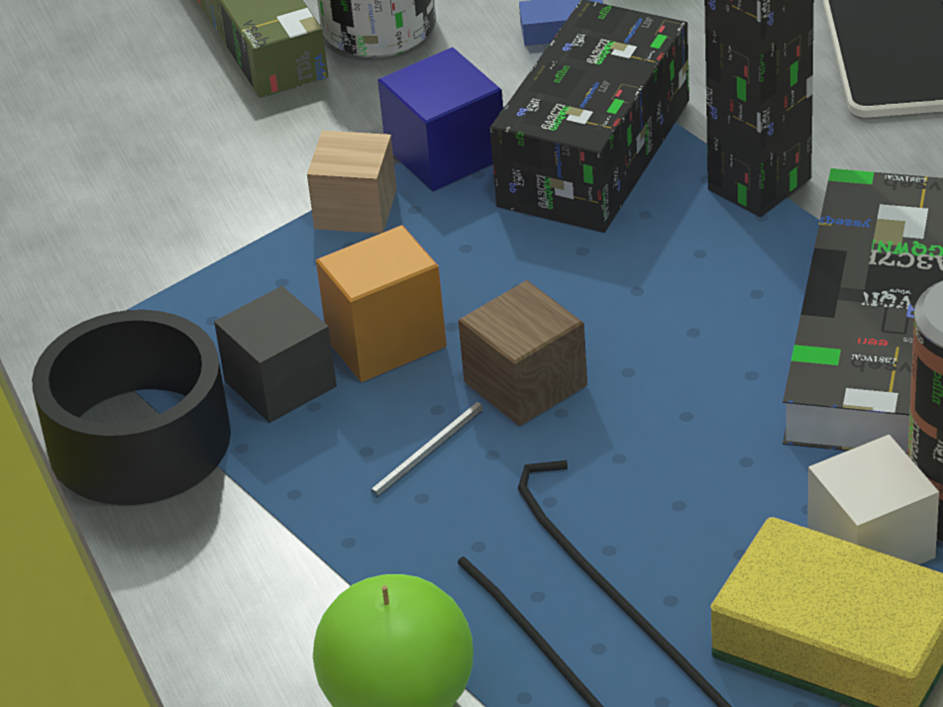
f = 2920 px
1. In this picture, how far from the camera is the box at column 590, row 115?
1.58 m.
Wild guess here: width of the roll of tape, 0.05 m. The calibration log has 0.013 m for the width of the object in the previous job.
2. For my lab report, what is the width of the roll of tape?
0.09 m.
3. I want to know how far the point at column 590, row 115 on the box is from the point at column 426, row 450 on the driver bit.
0.23 m.
